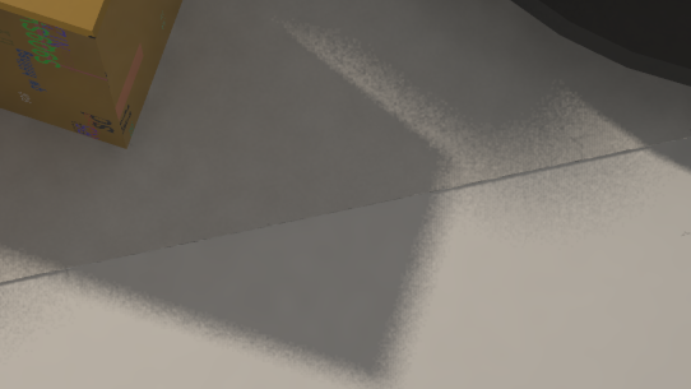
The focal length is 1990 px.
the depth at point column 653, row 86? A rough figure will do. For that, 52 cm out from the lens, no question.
52 cm
